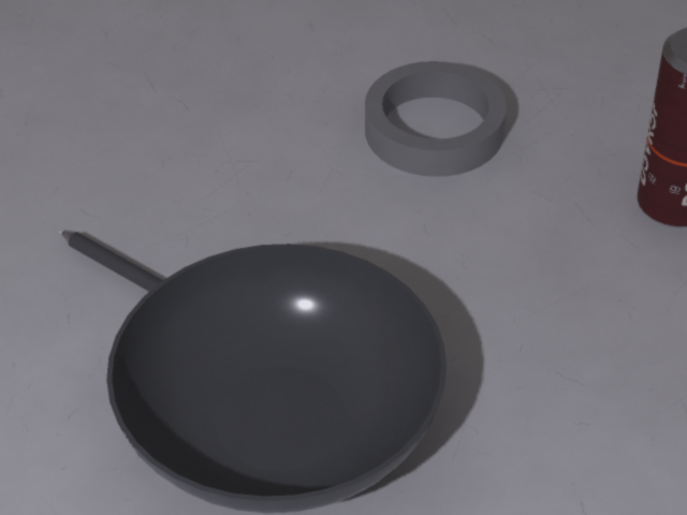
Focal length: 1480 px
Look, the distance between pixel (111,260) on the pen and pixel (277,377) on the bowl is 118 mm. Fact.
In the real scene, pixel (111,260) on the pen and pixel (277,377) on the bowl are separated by 118 mm, point to point.
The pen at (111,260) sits 775 mm from the camera.
